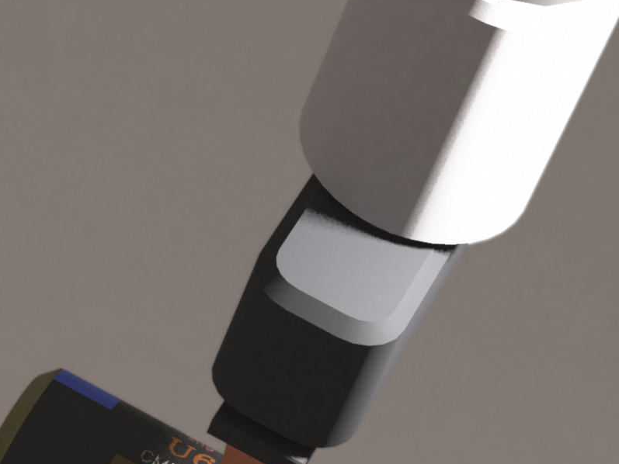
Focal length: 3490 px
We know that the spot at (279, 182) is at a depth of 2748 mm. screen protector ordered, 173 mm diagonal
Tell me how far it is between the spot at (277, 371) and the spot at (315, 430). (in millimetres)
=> 18
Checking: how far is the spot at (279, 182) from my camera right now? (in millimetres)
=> 2748
